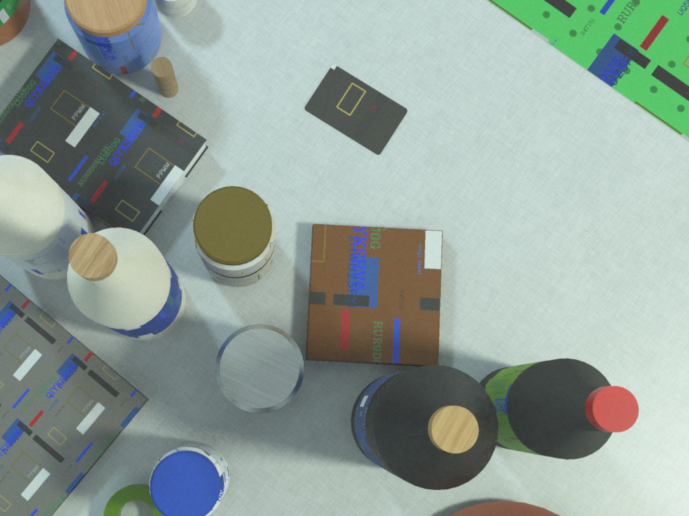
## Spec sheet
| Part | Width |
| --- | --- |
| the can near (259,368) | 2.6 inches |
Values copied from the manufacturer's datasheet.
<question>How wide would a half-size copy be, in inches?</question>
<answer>1.3</answer>
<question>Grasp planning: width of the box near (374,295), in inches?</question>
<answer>4.3</answer>
